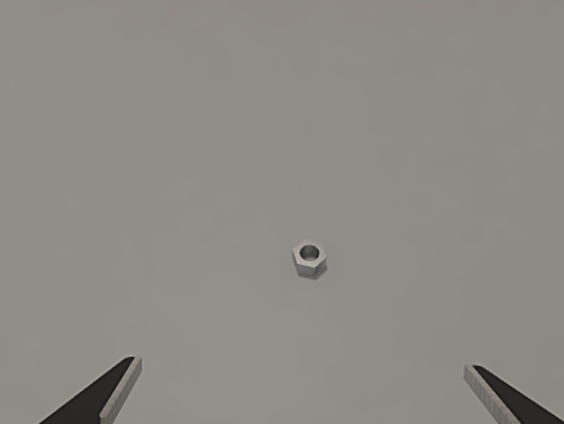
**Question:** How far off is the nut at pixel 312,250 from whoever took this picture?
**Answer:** approximately 27 cm

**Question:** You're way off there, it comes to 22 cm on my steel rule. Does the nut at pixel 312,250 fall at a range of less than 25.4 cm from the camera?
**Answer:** yes

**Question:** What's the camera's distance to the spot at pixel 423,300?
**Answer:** approximately 20.8 cm

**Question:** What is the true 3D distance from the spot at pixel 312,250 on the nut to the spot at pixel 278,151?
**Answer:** approximately 6.7 cm

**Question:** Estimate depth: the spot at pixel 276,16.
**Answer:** approximately 34.9 cm

